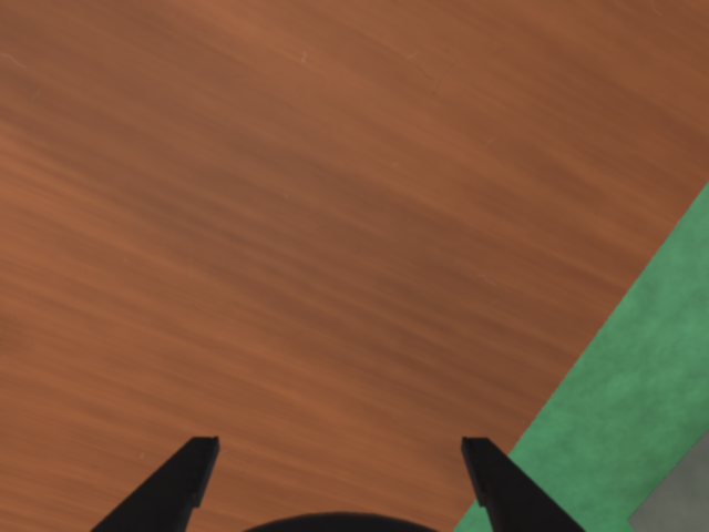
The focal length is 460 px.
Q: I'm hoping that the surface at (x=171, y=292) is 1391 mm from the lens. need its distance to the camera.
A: 197 mm
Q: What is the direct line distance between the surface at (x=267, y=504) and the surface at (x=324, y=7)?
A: 234 mm
